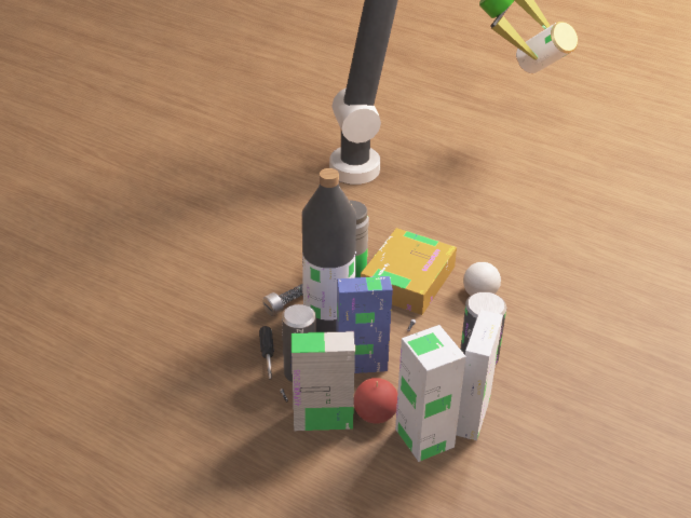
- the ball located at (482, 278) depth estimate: 6 feet
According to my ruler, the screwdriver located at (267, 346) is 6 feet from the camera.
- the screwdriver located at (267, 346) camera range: 6 feet
